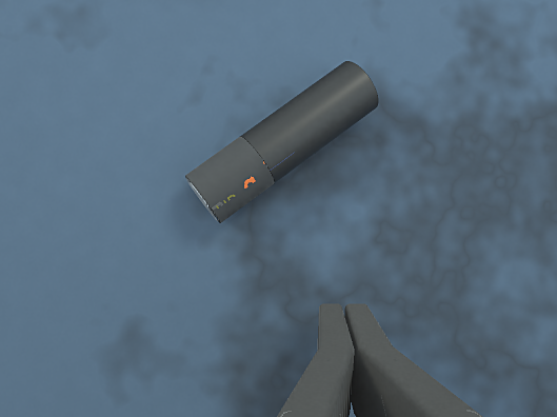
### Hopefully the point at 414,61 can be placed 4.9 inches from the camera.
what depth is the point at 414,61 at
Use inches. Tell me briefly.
It's roughly 5.5 inches from the lens.

